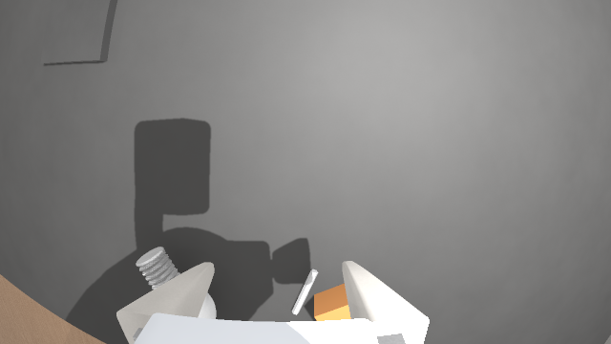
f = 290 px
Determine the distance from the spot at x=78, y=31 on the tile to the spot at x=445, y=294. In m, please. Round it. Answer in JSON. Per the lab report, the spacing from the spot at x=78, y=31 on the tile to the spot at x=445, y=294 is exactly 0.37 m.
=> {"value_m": 0.37}
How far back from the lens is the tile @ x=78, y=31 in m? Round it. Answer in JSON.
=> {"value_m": 0.16}
